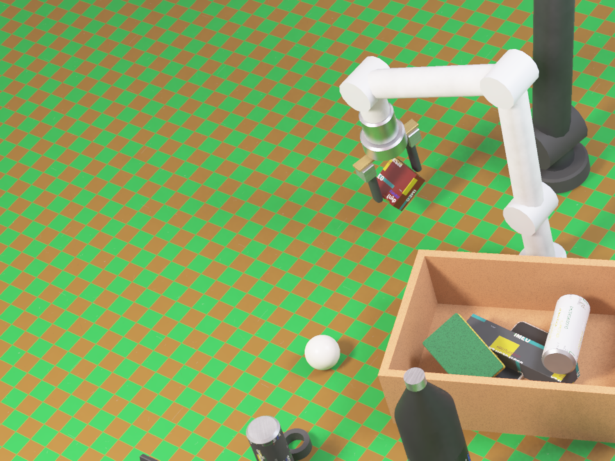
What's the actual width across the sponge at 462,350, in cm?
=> I'd estimate 7 cm.
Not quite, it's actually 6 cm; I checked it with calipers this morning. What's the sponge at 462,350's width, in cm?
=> 6 cm
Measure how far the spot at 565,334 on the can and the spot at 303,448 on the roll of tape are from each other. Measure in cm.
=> Straight line: 37 cm.
